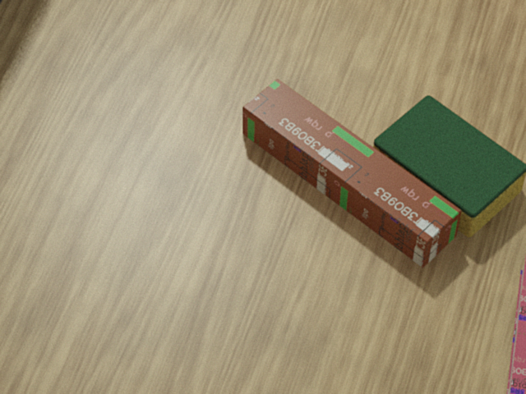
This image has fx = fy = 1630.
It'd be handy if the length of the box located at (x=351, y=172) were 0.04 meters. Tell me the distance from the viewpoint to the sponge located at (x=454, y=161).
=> 1.33 meters.
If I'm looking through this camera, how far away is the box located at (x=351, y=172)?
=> 1.31 meters.
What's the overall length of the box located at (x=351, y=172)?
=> 0.2 meters.
